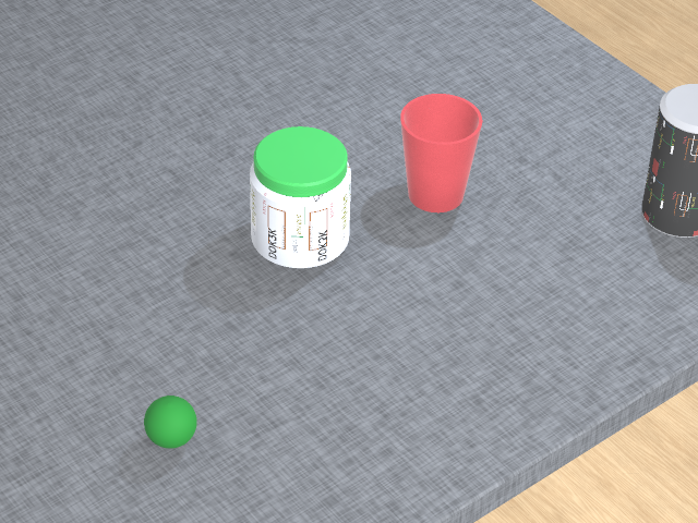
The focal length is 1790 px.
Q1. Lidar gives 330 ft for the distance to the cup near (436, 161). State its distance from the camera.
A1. Roughly 4.9 ft. The 330 ft figure must have the wrong number or unit.

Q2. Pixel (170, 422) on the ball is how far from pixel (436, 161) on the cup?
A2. around 1.1 ft

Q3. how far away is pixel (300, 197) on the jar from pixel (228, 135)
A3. around 0.7 ft

